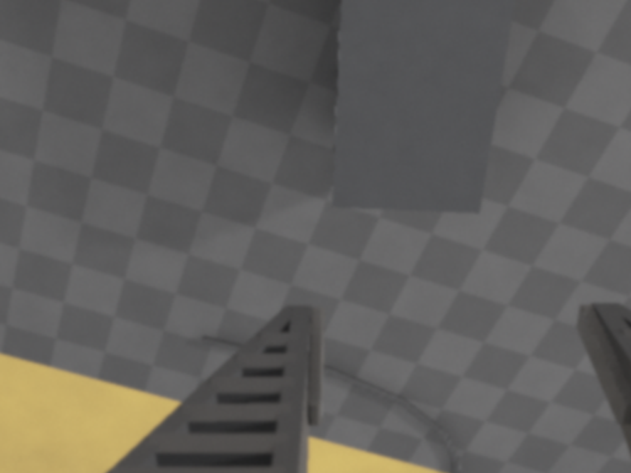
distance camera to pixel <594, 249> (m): 0.29
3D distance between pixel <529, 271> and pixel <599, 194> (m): 0.04
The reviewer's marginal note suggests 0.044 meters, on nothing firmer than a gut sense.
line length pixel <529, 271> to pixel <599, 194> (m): 0.04
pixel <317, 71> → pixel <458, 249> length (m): 0.089
